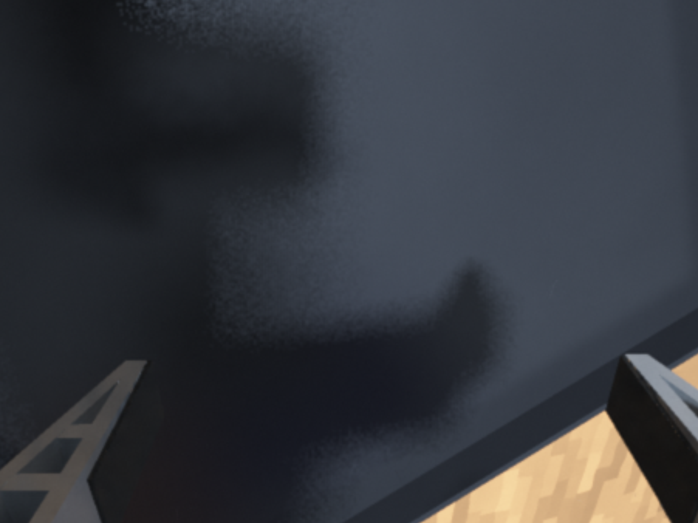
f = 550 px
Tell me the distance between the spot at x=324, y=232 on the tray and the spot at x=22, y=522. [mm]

113

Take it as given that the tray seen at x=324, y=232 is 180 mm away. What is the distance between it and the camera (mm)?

180

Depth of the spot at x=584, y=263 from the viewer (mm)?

223

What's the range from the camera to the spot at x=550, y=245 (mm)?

213

